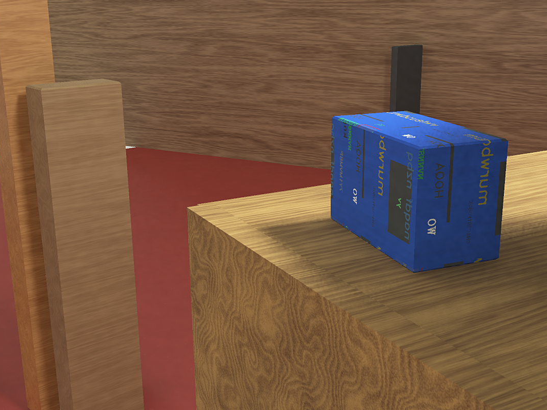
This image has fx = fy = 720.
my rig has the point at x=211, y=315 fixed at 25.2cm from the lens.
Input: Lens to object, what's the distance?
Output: 25.2cm
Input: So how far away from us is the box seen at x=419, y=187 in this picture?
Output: 18.9cm
